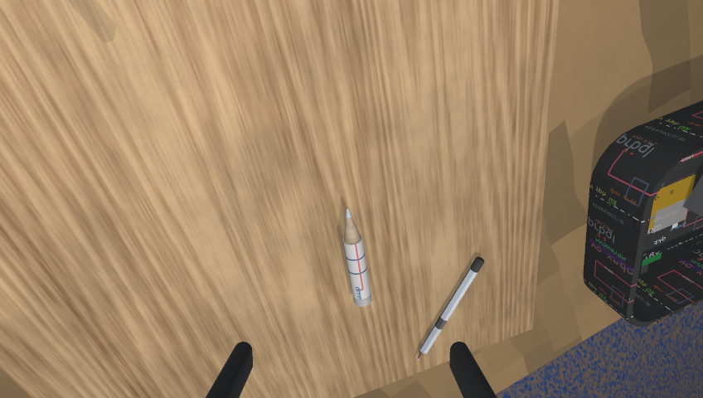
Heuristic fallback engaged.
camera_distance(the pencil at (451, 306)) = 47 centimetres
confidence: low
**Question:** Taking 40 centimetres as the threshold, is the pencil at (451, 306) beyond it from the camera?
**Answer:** Nope.

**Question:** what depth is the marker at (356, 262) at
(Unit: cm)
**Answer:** ~28 centimetres.

